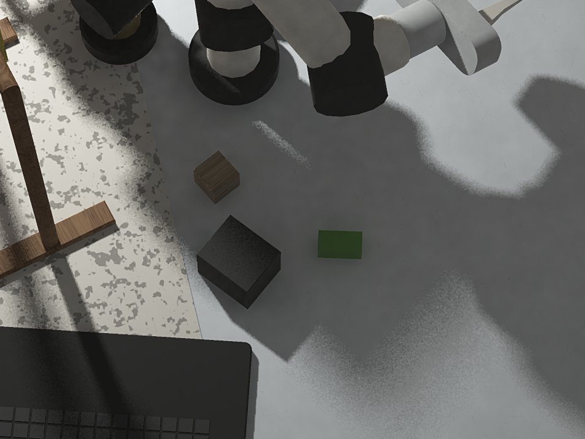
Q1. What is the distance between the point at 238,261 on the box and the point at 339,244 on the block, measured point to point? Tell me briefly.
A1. Roughly 0.13 metres in a straight line.

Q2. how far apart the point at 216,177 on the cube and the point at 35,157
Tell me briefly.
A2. Just about 0.32 metres.

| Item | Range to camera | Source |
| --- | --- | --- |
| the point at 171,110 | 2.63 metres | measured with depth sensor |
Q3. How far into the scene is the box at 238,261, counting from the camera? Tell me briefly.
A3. 2.5 metres from the camera.

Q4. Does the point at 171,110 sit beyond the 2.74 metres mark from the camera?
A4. No.

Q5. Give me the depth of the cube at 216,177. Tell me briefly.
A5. 2.56 metres.

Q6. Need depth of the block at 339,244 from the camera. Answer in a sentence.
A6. It's 2.55 metres away.

